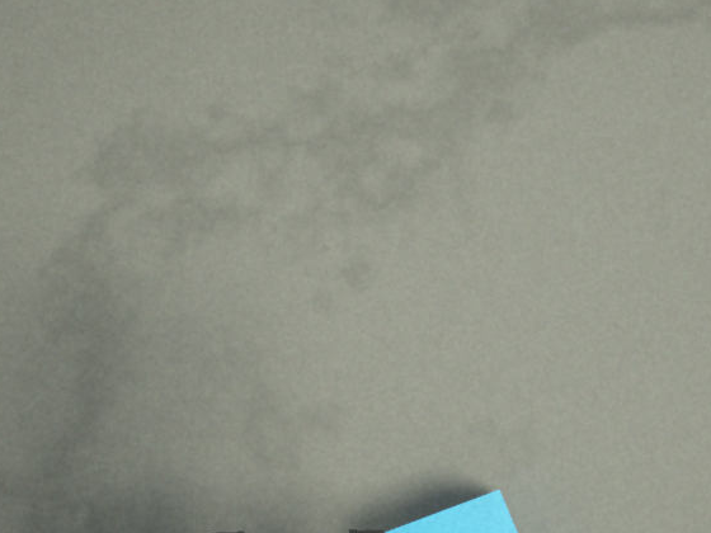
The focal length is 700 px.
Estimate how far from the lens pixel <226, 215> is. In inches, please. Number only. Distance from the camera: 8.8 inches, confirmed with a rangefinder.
8.8
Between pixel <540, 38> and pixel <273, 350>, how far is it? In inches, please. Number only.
5
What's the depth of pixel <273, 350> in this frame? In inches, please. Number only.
8.1
